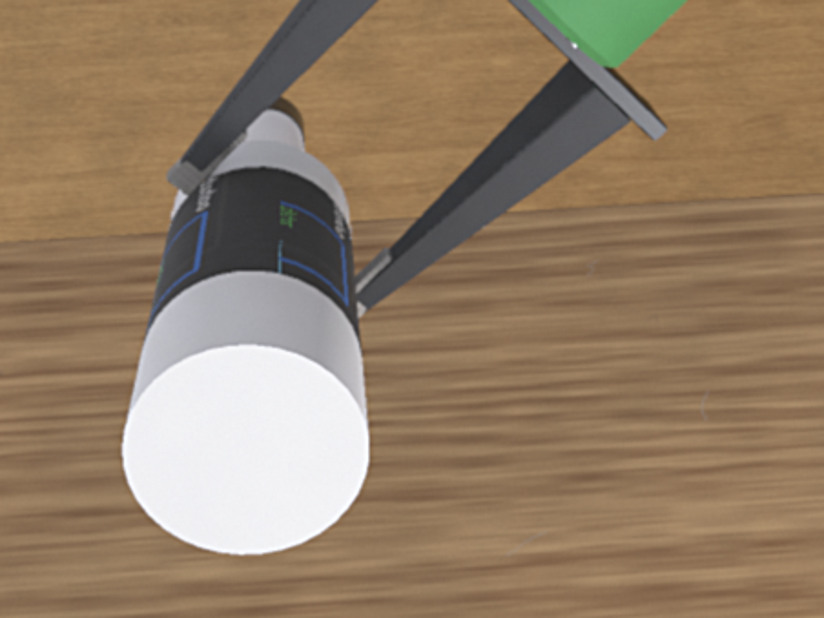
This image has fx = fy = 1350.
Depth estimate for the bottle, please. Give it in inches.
12.7

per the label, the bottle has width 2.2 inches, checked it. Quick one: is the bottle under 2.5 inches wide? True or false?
true

